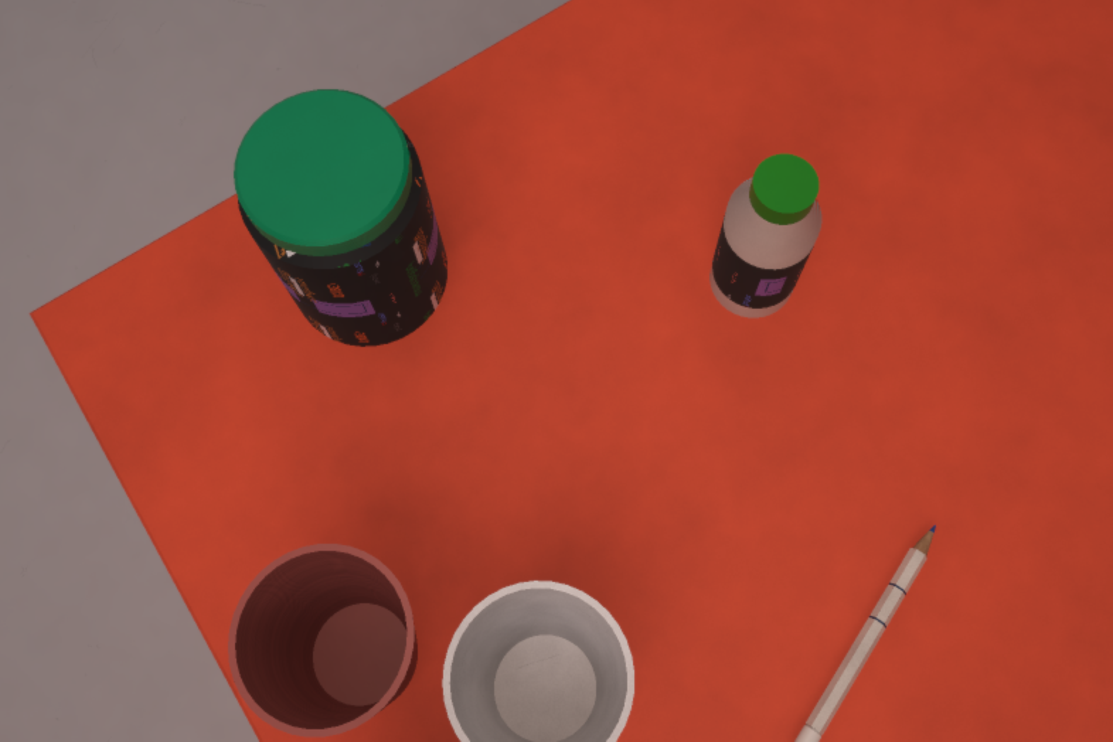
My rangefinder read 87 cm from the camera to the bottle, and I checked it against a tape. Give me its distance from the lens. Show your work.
Depth ≈ 87.0 cm (your figure)
Answer: 87.0 cm
